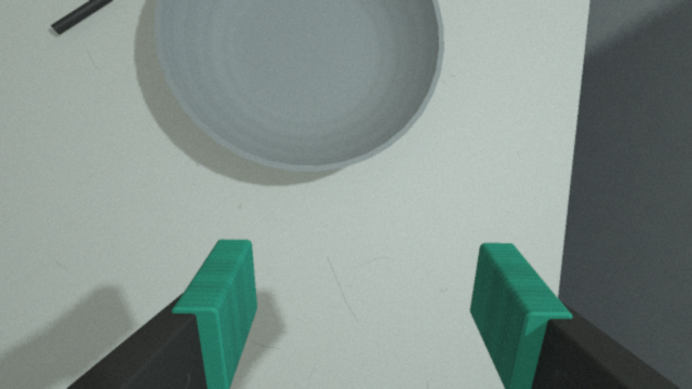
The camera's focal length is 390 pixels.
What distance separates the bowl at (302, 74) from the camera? 8.7 in
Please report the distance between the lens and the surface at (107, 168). 8.1 in
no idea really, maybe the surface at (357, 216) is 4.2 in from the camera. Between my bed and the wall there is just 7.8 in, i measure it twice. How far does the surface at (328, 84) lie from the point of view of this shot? 8.8 in
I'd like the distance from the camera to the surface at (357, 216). 8.8 in
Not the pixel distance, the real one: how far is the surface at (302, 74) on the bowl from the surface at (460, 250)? 5.4 in
